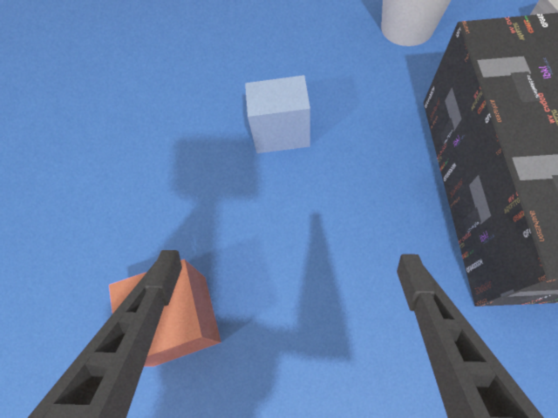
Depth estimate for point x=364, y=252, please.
Its depth is about 0.259 m.
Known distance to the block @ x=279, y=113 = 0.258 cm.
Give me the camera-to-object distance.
That 0.258 cm doesn't fit this picture. I'd estimate 0.258 m.
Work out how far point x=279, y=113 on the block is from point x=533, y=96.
I'd say 0.157 m.
